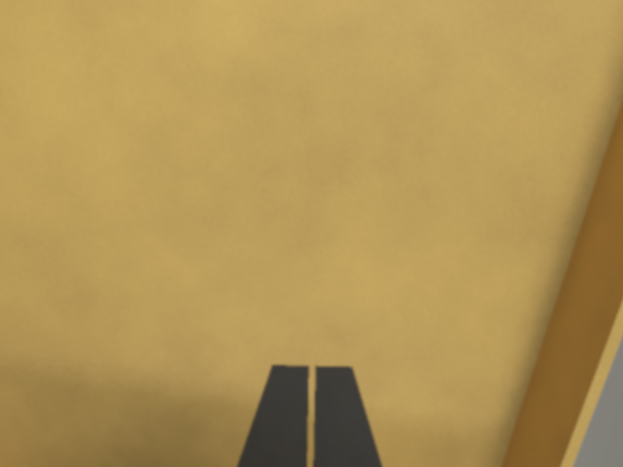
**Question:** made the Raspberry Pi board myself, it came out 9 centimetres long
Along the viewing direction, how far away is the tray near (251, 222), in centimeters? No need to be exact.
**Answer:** Depth: 20 centimetres.

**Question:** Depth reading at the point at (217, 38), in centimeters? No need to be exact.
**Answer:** Looks like 18 centimetres.

